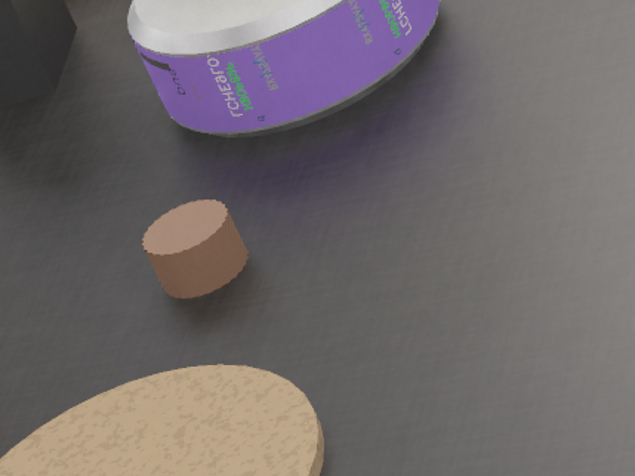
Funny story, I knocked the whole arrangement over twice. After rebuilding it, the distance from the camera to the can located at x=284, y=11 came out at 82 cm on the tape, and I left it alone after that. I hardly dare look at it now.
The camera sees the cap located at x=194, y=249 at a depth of 77.5 cm.
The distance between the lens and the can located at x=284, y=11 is 82 cm.
